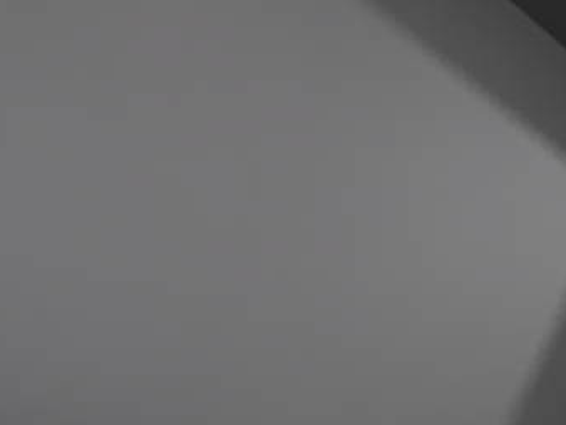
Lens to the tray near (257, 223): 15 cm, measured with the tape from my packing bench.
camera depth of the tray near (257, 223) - 15 cm.
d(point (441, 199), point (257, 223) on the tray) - 4 cm.
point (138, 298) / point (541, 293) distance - 8 cm.
